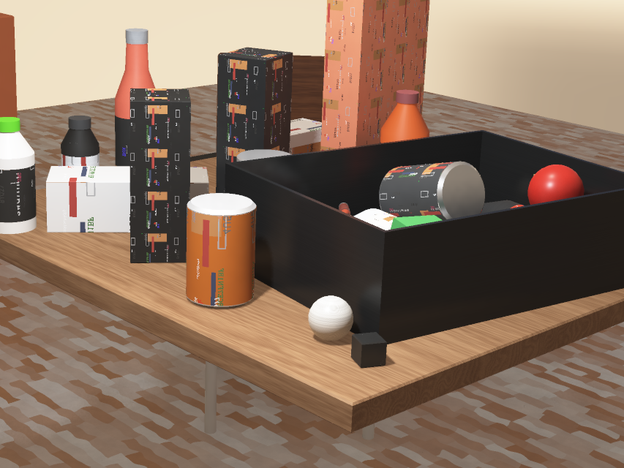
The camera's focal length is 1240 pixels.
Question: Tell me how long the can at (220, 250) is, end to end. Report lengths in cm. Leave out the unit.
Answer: 12.5

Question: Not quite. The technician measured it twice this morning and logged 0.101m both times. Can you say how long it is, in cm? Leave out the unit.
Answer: 10.1

